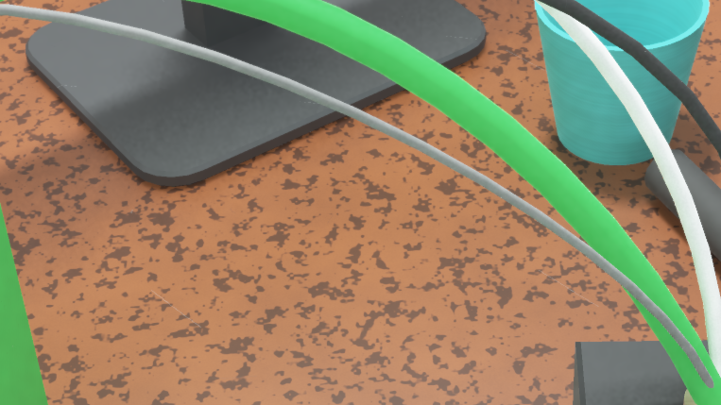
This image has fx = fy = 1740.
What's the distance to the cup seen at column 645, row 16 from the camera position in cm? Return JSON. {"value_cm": 89.5}
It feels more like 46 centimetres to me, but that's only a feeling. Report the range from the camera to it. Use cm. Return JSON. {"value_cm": 89.5}
